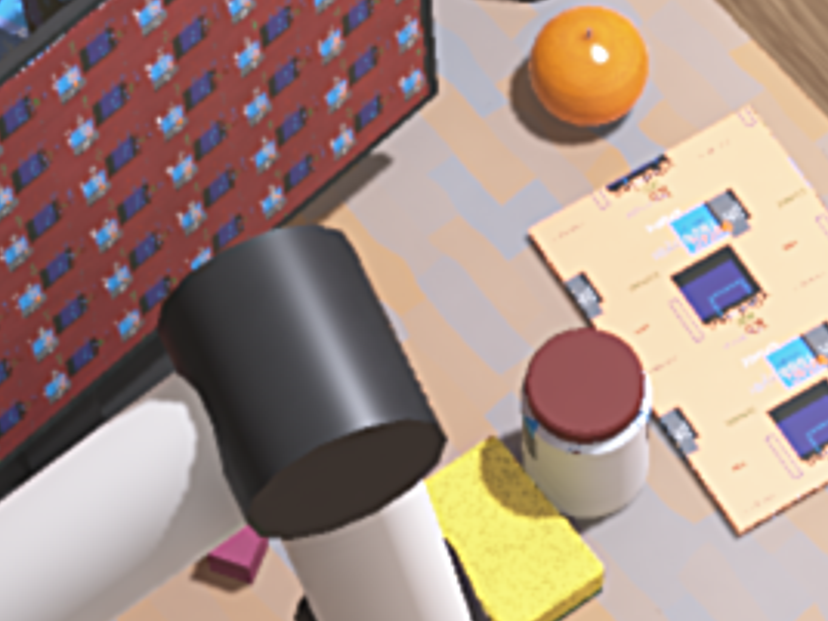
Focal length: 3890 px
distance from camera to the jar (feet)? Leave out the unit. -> 7.1
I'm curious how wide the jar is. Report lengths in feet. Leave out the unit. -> 0.2
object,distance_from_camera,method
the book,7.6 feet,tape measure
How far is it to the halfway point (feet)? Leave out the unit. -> 3.8
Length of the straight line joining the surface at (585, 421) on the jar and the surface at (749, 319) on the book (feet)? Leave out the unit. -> 0.6
